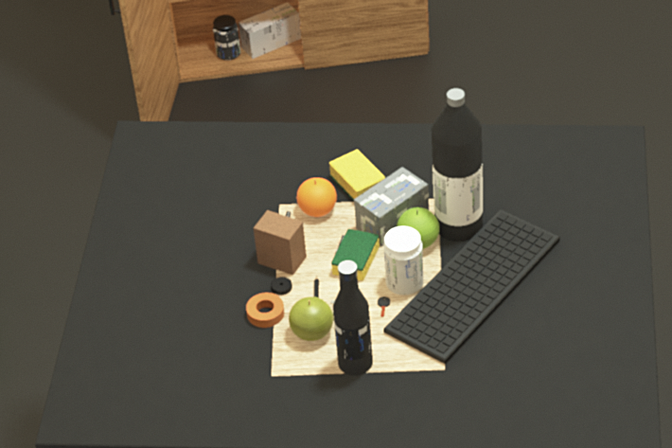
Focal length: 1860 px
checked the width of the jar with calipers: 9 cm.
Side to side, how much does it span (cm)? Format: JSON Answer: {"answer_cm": 9}
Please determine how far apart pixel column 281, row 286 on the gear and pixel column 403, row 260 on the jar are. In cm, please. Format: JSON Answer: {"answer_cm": 32}
